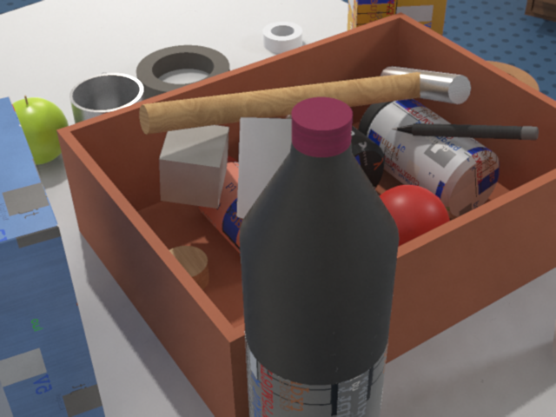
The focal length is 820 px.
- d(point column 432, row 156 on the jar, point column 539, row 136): 0.1m
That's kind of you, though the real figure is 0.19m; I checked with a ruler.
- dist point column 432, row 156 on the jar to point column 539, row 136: 0.19m
